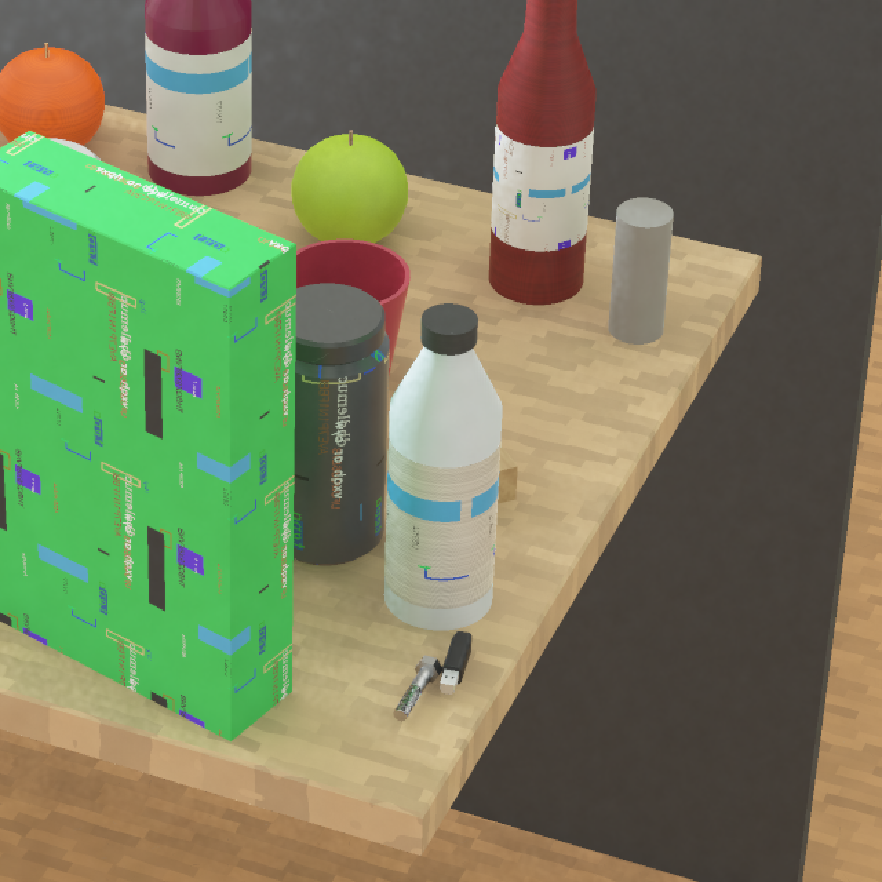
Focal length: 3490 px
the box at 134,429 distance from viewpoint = 1.78 metres
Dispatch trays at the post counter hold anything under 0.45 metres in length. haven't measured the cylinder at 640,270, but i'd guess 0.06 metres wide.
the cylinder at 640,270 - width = 0.03 metres
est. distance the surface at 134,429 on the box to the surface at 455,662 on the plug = 0.24 metres
